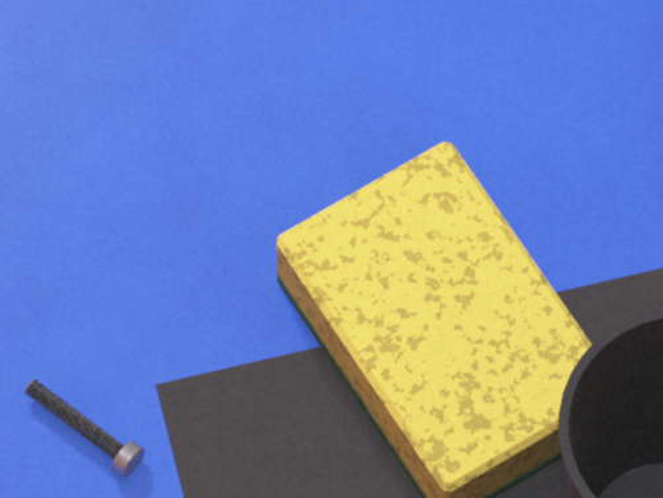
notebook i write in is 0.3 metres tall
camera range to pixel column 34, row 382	1.43 metres
